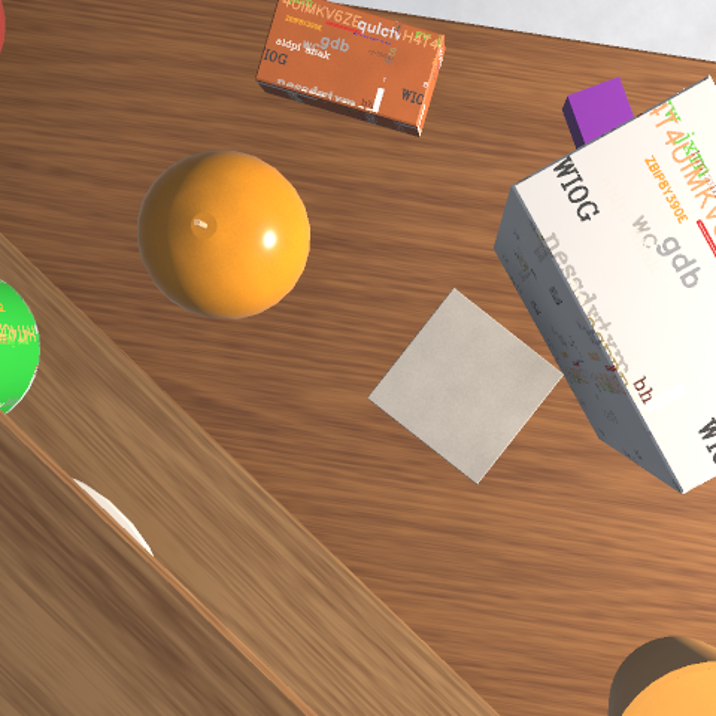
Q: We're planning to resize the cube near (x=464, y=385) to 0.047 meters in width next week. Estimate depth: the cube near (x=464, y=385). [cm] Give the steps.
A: True size ≈ 5.8 cm
Endpoints: (410, 342), (520, 429)
Size in pixels = sqrt((520 - 410)^2 + (429 - 342)^2) = 140 px
Focal length ≈ 940 px
Depth = focal length * true size / size in pixels = 940 * 5.8 / 140 = 38.9 cm
